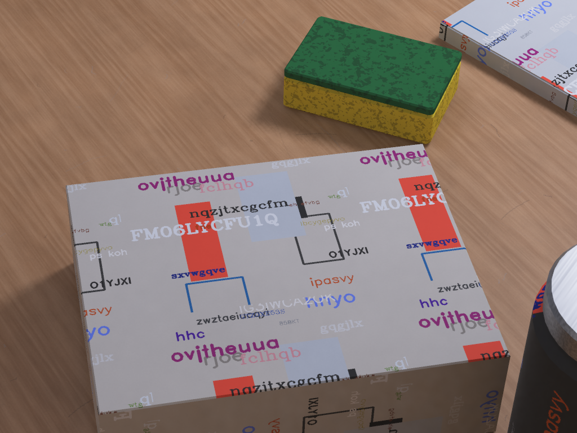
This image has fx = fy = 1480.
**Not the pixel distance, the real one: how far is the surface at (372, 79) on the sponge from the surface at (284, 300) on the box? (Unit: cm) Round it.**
23 cm

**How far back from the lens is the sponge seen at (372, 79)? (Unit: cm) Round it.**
94 cm

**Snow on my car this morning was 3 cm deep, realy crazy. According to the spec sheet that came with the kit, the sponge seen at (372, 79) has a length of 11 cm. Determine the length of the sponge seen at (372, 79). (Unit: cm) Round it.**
11 cm

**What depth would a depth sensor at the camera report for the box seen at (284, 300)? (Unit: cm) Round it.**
78 cm

